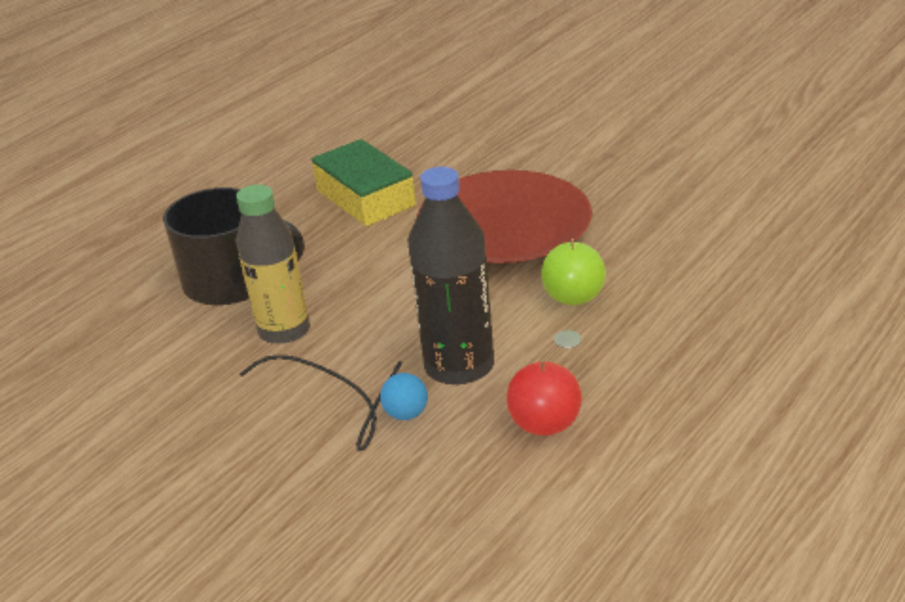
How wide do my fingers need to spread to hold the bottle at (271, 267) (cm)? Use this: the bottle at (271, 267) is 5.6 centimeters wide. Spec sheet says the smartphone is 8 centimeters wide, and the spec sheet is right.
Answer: 5.6 centimeters
